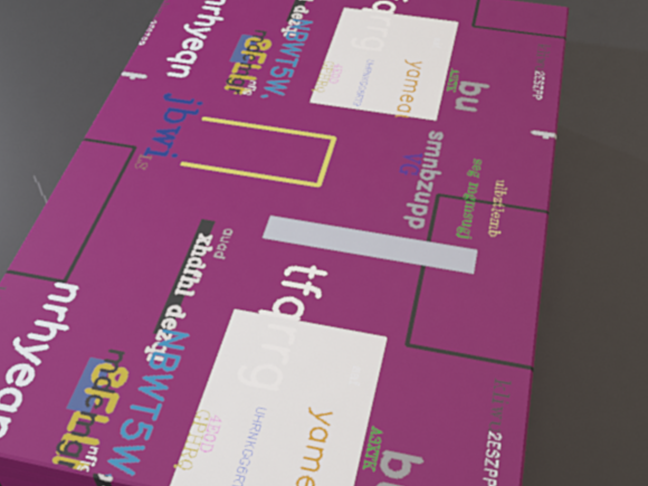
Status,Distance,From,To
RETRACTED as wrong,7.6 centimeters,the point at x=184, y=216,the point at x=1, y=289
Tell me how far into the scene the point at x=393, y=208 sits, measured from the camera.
28.4 centimeters

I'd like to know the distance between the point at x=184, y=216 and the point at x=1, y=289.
5.9 centimeters

